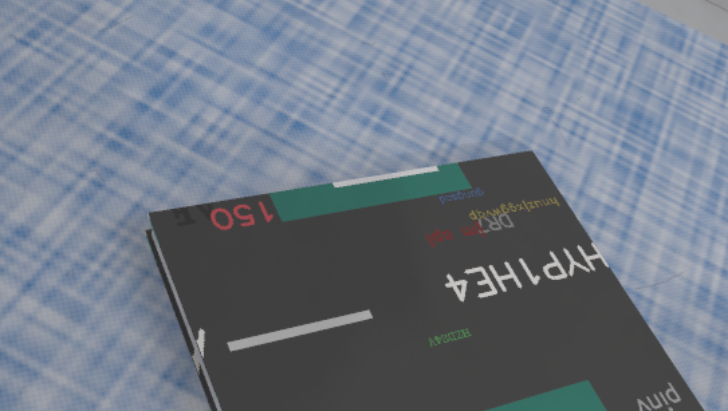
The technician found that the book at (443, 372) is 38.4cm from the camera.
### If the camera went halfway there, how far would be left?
It works out to 19.2cm.

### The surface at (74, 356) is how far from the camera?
Measured from the camera, the surface at (74, 356) is 35.9cm away.

